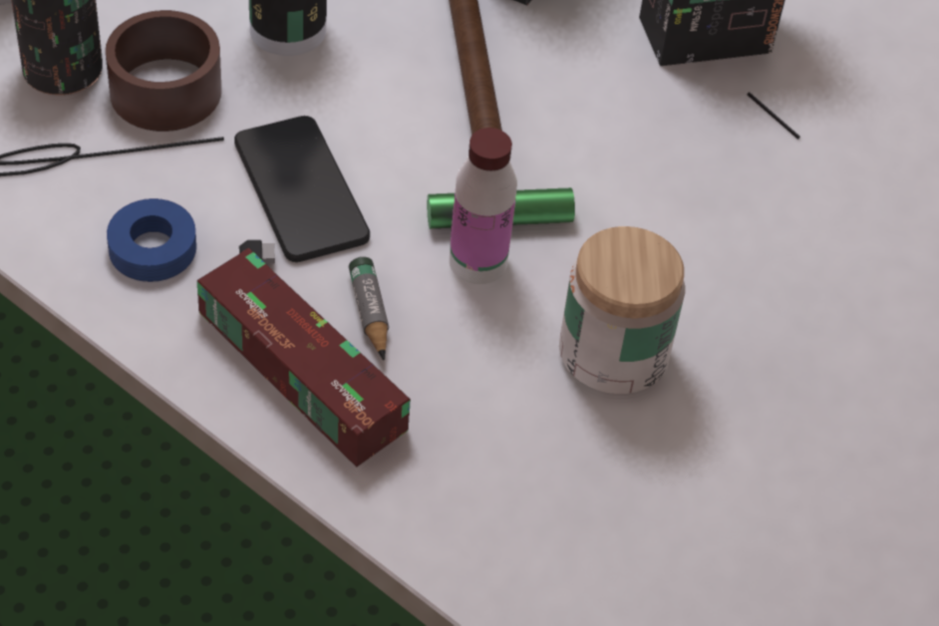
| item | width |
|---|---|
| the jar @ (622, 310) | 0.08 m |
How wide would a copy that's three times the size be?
0.24 m
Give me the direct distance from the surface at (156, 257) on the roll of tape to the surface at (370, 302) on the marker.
about 0.17 m
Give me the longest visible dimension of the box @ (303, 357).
about 0.19 m
